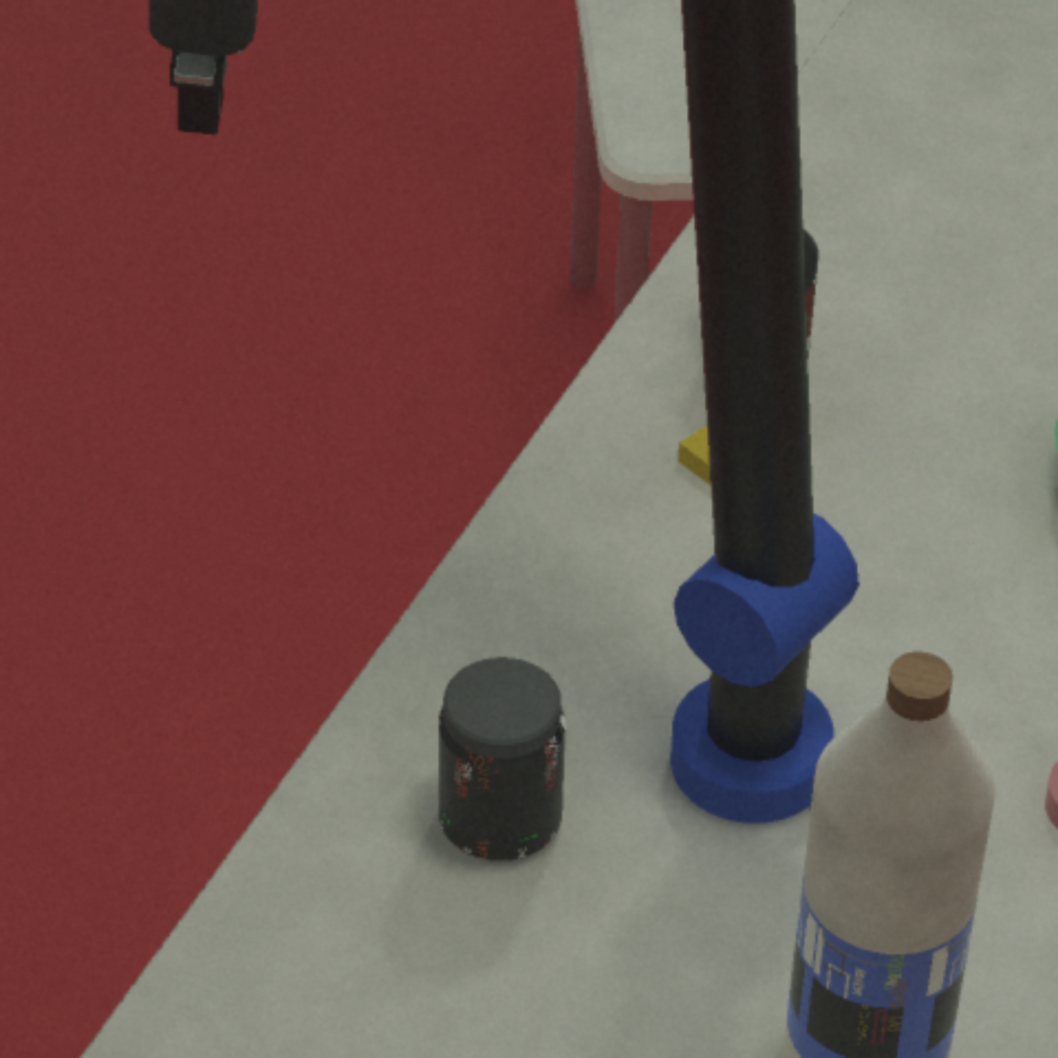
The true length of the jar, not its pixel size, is 0.4 ft.
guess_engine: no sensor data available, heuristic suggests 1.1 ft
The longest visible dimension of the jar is 0.4 ft.
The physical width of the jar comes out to 0.2 ft.
